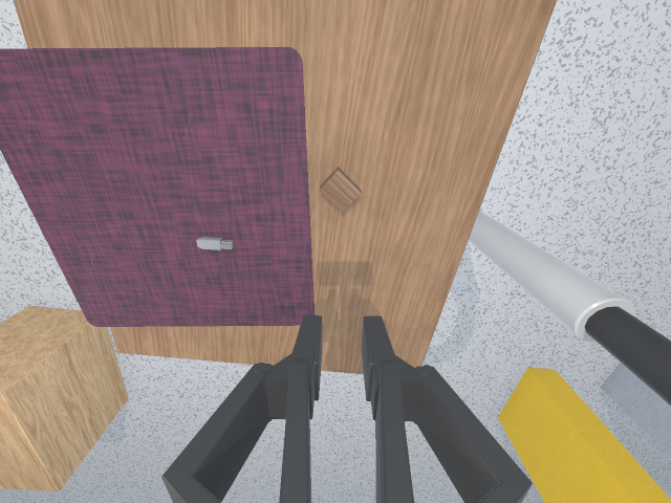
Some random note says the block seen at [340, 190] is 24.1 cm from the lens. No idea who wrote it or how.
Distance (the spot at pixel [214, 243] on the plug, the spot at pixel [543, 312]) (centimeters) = 148.3
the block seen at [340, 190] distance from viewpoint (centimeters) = 33.1
